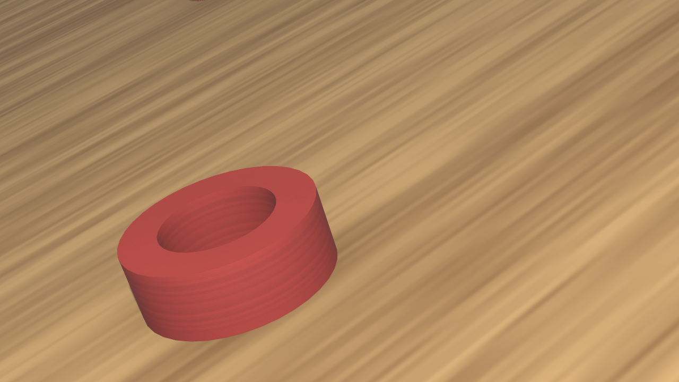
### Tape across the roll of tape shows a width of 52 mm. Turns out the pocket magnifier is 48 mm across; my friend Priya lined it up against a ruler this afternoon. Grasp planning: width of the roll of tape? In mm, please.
52

